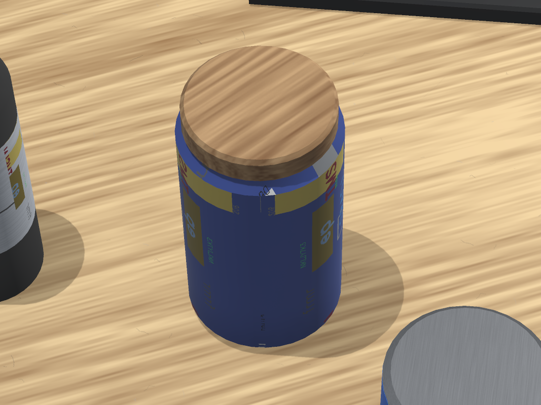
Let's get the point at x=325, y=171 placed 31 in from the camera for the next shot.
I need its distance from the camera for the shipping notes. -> 33.7 in.
